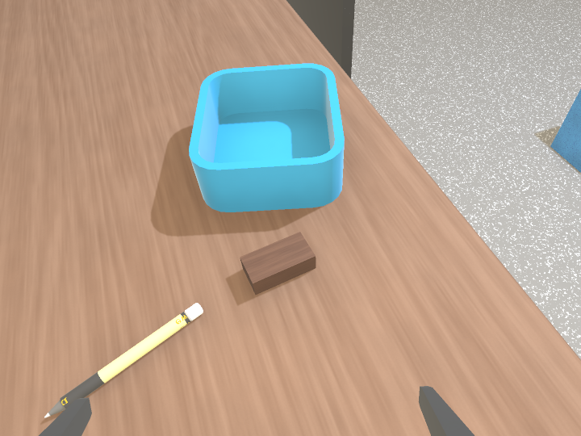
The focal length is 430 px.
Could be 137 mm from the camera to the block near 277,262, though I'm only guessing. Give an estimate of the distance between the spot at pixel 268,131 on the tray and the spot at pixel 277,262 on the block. around 147 mm
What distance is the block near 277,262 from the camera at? around 279 mm
